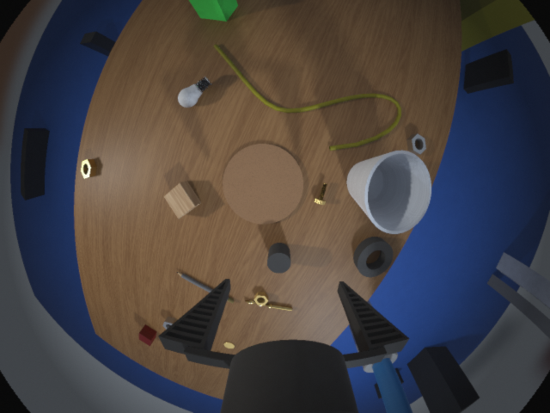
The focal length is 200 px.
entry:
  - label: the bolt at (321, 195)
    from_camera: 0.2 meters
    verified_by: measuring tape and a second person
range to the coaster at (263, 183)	0.204 meters
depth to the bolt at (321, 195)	0.2 meters
